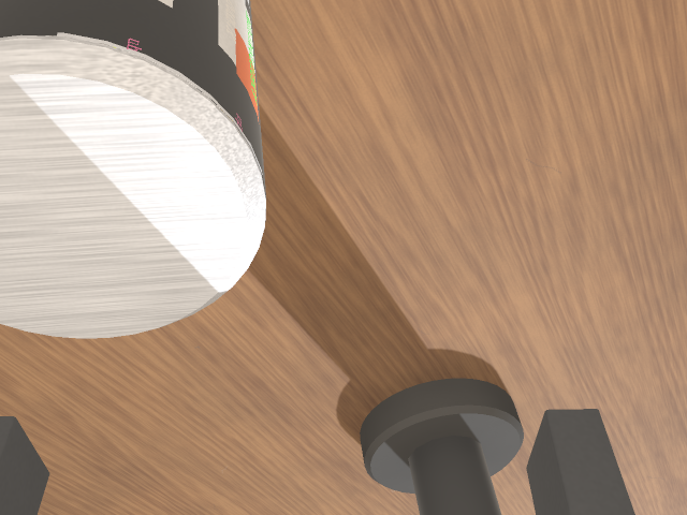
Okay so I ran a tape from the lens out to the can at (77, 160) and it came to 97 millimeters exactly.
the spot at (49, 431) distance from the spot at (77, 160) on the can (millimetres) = 219
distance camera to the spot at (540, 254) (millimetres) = 247
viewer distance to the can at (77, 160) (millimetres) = 97
